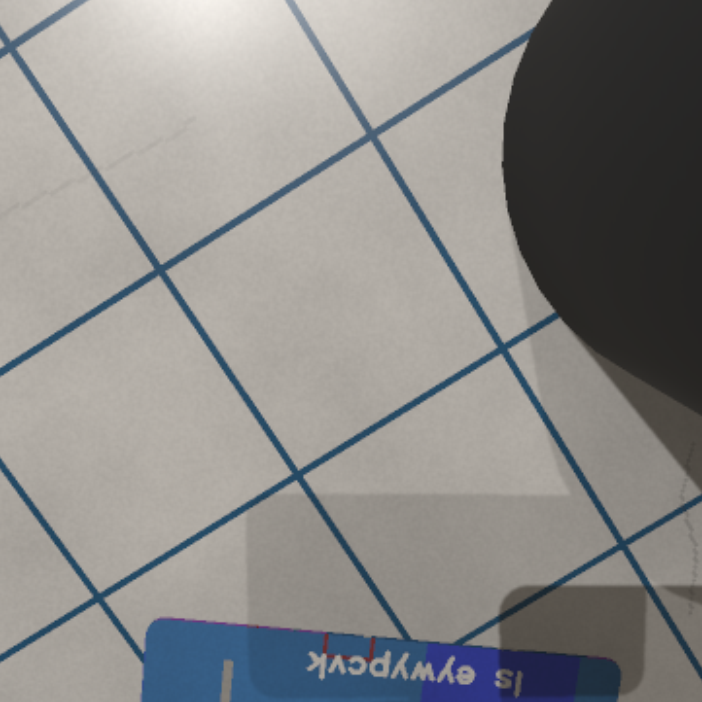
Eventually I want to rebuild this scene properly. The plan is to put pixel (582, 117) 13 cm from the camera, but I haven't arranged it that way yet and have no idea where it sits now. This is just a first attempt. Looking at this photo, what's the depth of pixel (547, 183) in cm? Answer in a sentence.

Along the camera's viewing axis, pixel (547, 183) is 10.1 cm out.

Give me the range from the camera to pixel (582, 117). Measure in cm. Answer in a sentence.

The range from the camera to pixel (582, 117) is 7.8 cm.

